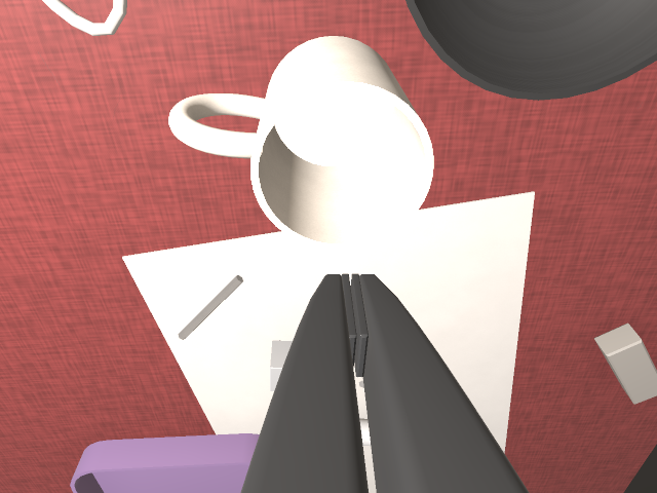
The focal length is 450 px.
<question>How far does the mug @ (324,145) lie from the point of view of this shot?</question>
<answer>24.1cm</answer>
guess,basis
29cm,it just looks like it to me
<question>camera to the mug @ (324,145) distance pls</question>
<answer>24.1cm</answer>
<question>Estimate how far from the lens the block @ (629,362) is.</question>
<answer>33.1cm</answer>
